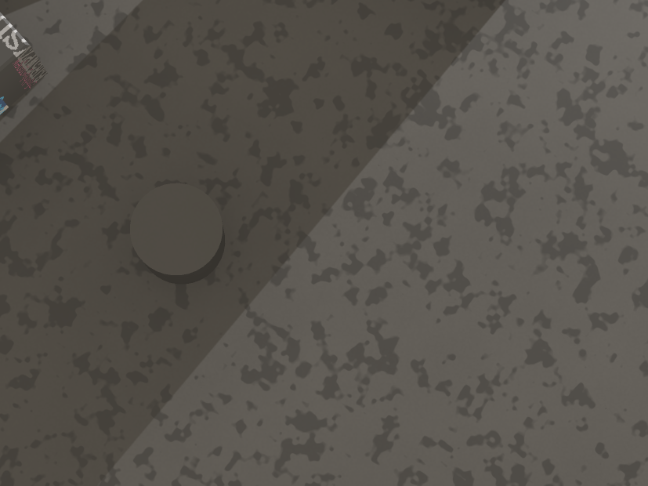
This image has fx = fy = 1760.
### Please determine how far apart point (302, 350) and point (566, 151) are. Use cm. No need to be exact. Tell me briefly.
Straight line: 9 centimetres.

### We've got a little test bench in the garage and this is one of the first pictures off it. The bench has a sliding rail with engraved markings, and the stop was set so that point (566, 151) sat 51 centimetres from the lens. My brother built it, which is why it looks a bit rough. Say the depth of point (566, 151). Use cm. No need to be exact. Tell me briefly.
51 centimetres from the camera.

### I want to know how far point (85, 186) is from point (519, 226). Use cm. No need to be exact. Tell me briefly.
I get 13 centimetres.

